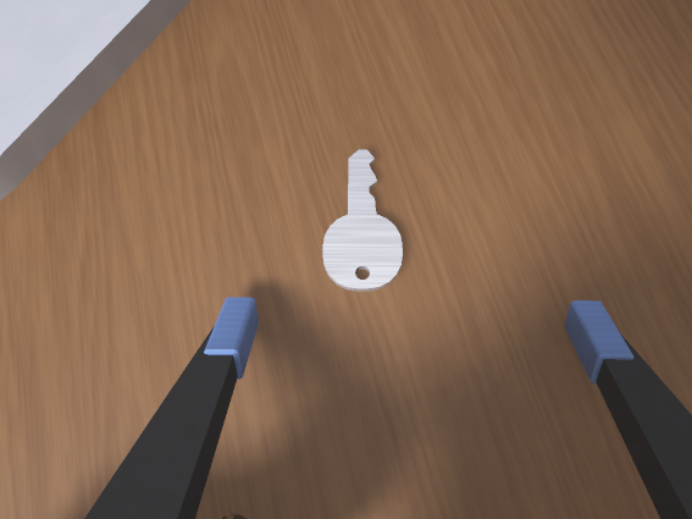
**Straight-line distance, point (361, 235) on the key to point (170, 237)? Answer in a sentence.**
It's about 5.5 cm.

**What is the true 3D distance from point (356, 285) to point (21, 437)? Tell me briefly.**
9.3 cm or so.

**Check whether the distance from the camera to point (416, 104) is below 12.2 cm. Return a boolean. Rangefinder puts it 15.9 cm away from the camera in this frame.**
false

